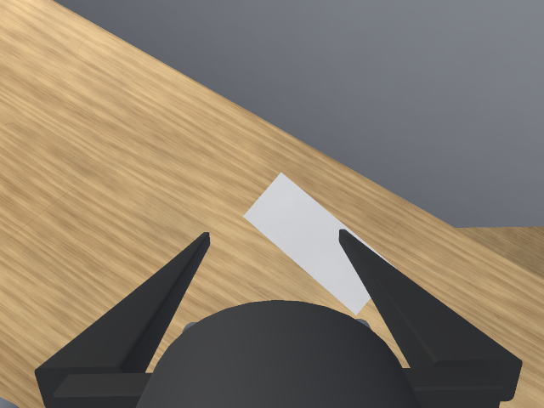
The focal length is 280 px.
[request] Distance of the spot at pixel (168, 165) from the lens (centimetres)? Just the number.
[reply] 21.6
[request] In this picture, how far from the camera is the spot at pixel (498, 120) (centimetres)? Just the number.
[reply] 35.3
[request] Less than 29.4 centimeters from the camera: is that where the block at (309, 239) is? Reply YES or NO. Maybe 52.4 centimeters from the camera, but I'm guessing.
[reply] YES
